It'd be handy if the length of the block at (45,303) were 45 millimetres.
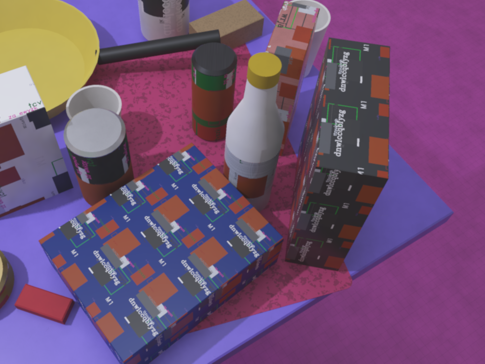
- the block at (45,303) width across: 27 millimetres
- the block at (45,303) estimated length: 59 millimetres
